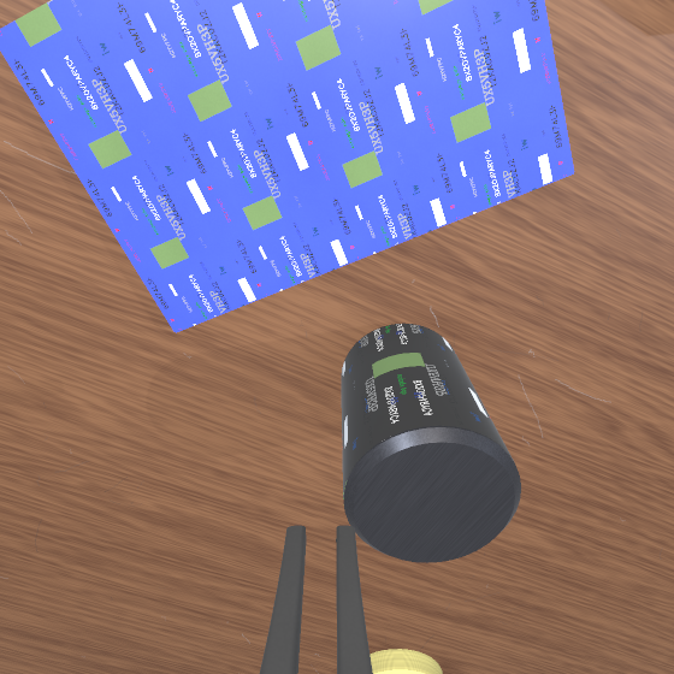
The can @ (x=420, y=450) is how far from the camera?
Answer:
170 mm
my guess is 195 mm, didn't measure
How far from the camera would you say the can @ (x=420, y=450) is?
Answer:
170 mm
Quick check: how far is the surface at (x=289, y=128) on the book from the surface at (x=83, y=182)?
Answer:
106 mm
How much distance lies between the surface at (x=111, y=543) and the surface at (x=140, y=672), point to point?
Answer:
169 mm
